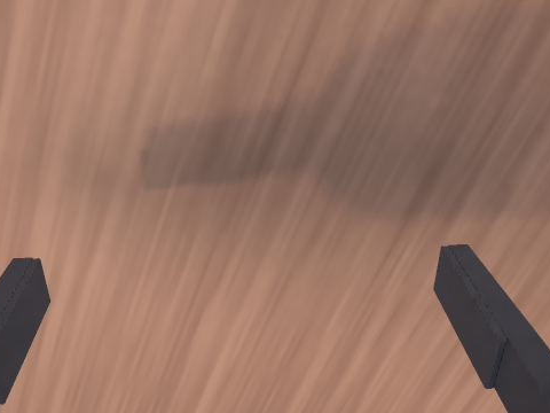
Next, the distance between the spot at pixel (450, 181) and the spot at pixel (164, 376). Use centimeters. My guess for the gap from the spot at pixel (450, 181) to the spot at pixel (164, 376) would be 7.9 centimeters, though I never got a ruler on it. 13.3
